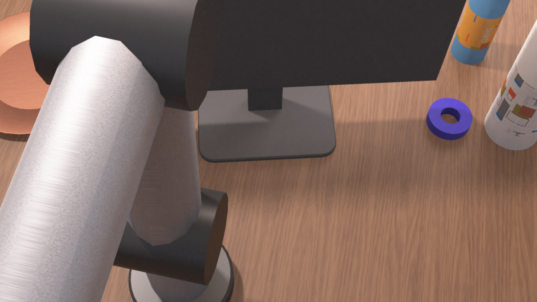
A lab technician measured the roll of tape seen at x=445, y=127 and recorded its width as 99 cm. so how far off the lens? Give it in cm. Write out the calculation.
99 cm can't be right, so I'll go by the picture.
Physical size ~ 7.0 cm
Endpoints: (429, 109), (469, 128)
Apparent size = sqrt((469 - 429)**2 + (128 - 109)**2) = 44 px
Focal length ~ 660 px
Depth = focal length * physical size / apparent size = 660 * 7.0 / 44 = 105.0 cm
